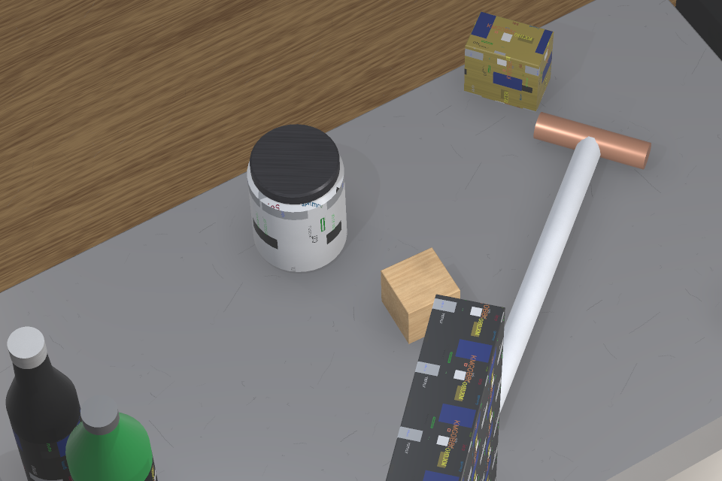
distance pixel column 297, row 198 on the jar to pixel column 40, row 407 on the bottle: 0.32 metres
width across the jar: 0.09 metres
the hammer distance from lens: 2.21 metres
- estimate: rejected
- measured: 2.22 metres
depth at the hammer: 2.22 metres
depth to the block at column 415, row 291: 2.15 metres
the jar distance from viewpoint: 2.12 metres
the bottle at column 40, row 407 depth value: 1.96 metres
